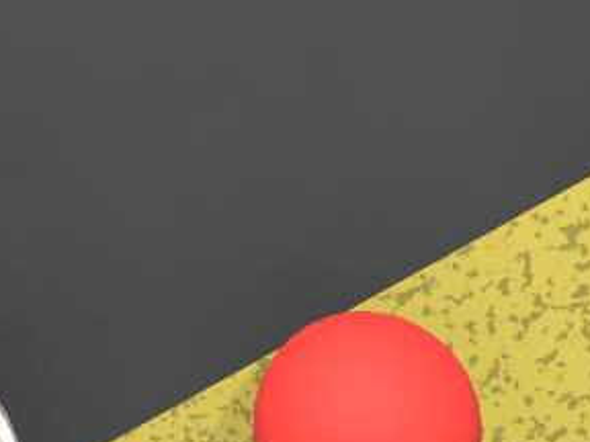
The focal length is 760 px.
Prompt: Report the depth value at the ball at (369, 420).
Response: 0.165 metres

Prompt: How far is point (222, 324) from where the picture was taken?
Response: 0.216 metres

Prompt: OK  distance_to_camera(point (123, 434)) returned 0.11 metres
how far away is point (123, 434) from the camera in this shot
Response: 0.11 metres

